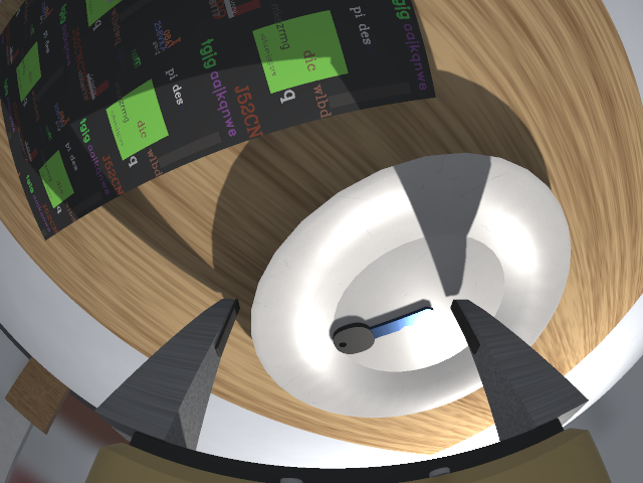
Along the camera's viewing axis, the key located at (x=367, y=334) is 0.125 meters out.
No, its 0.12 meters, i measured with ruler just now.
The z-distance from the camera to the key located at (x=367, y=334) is 0.12 meters.
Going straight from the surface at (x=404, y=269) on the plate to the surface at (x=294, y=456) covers 0.28 meters.
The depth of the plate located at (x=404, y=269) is 0.107 meters.
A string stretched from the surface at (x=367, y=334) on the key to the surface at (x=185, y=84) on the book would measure 0.125 meters.
